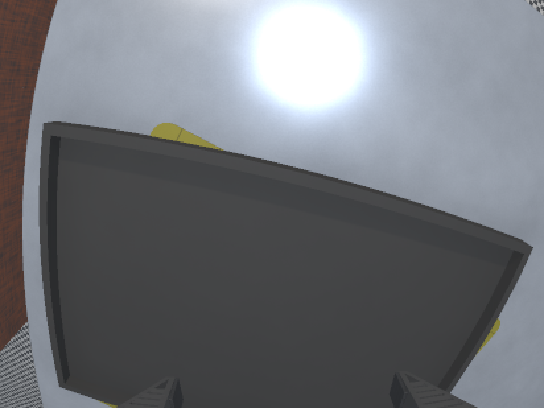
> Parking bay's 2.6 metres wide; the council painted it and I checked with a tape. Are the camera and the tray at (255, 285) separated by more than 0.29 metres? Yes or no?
No
